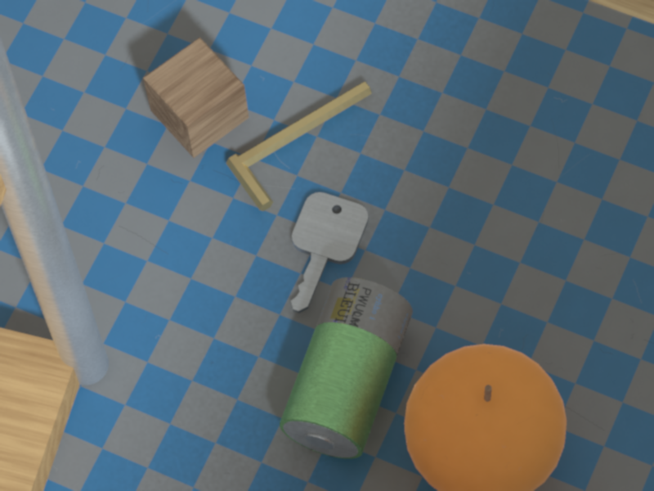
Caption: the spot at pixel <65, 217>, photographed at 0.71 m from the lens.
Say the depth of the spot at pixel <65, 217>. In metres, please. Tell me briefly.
You said it's 0.71 m.

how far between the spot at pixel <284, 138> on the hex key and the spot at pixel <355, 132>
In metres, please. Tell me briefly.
0.024 m

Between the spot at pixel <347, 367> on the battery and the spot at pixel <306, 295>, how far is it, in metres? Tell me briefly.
I get 0.044 m.

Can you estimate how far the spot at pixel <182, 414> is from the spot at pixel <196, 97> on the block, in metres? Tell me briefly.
Straight line: 0.102 m.

